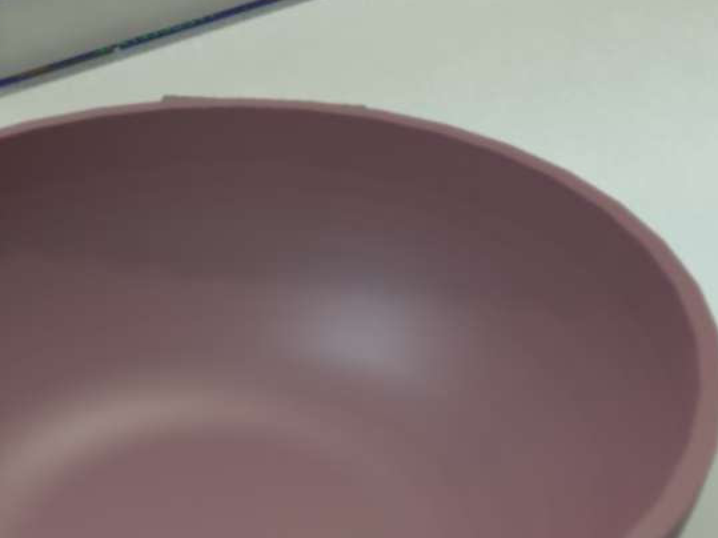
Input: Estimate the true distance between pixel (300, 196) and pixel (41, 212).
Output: Approximately 0.04 metres
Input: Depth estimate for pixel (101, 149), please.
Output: Approximately 0.245 metres
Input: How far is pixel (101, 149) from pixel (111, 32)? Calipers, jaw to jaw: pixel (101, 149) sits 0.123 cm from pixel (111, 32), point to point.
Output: About 0.123 metres, going by the photo. Is 0.123 cm a typo?
